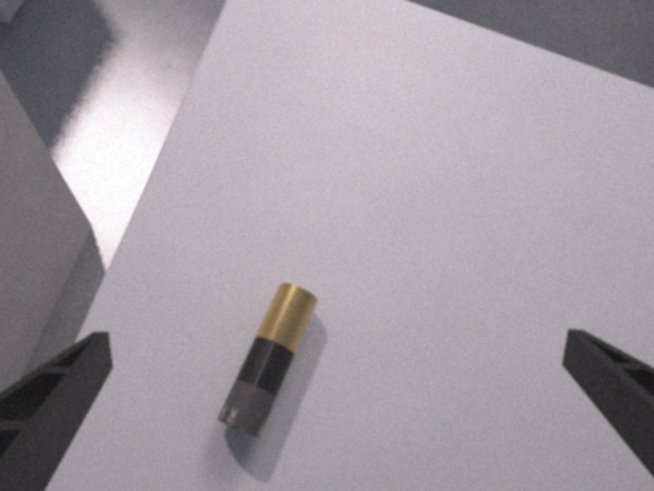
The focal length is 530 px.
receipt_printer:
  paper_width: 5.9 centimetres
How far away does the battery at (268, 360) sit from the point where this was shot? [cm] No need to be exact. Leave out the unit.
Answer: 24
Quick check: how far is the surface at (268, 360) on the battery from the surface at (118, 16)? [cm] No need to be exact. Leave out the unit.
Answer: 125
